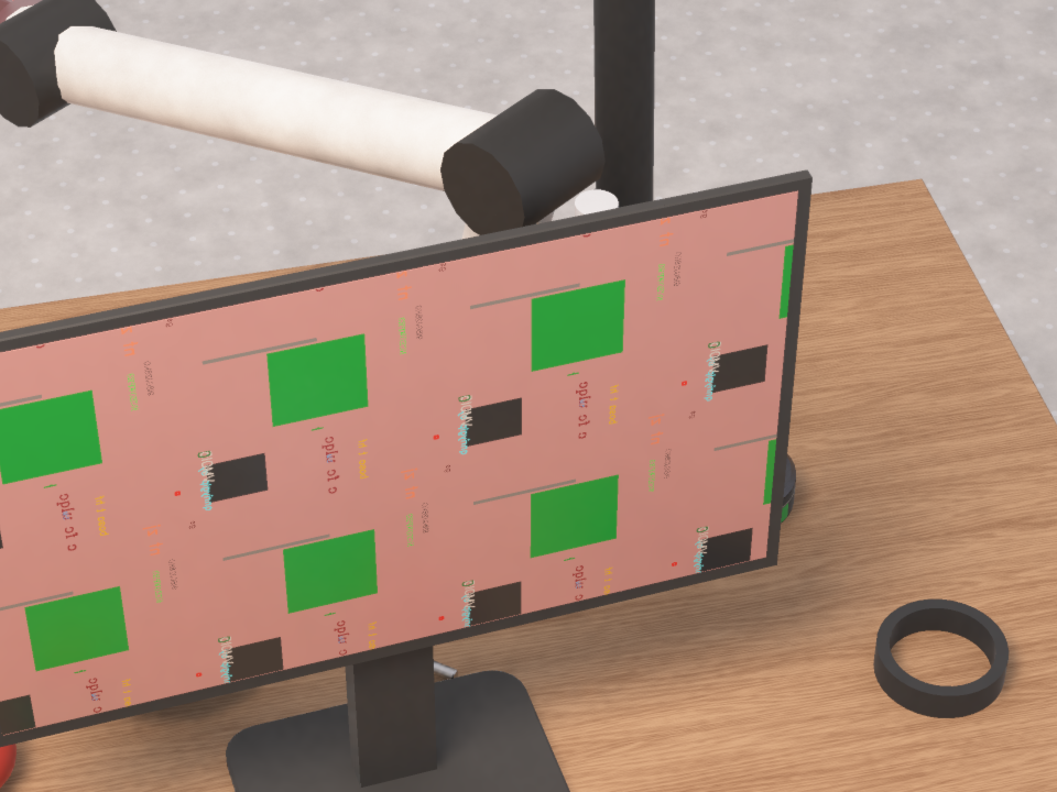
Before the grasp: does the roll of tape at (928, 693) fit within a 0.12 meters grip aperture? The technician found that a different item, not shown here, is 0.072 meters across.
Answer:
Yep.
